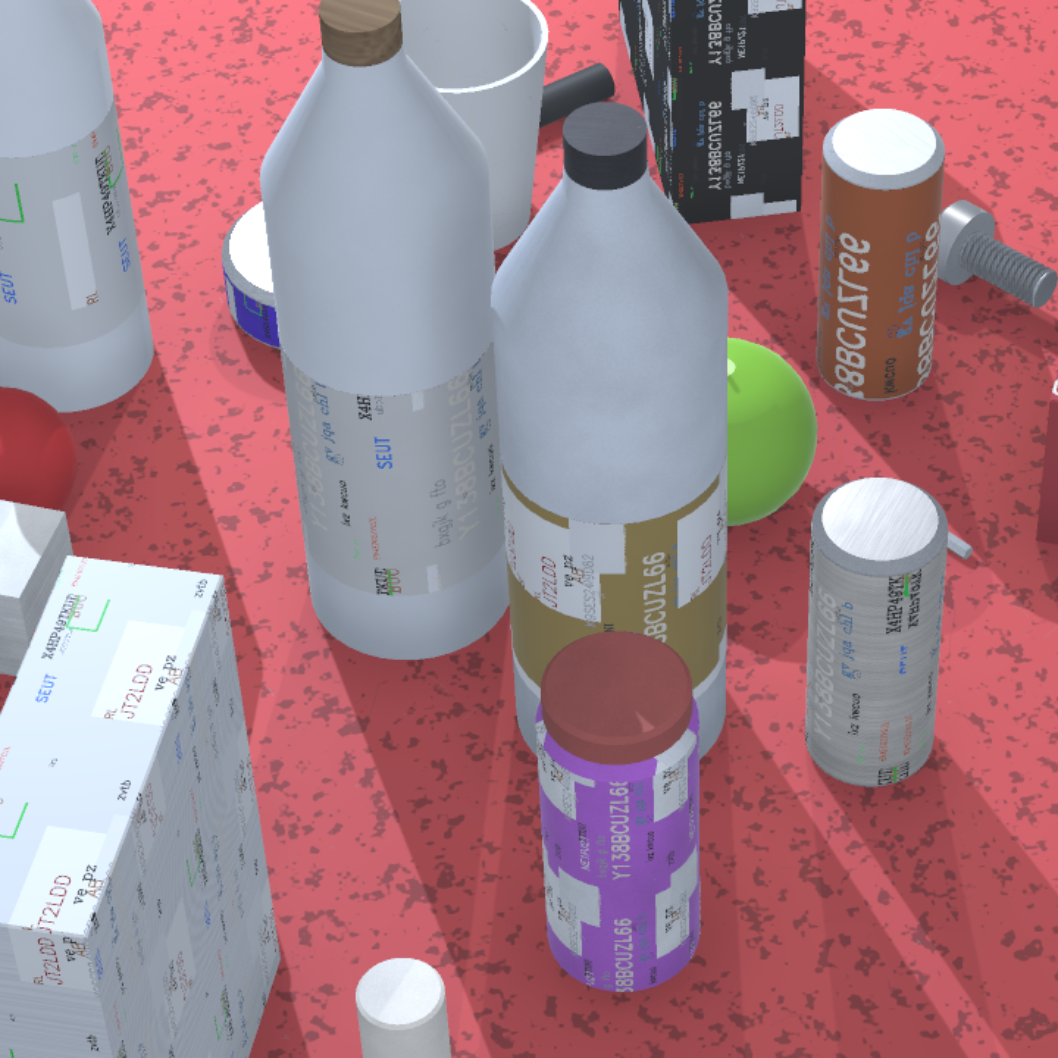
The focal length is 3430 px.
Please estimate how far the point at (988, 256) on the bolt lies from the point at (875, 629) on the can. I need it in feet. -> They're about 1 foot apart.
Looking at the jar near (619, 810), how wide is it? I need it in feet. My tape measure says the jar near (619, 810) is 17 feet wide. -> It looks closer to 0.2 feet, so I'd double-check that 17 feet.
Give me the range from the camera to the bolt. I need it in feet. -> Around 5.2 feet.
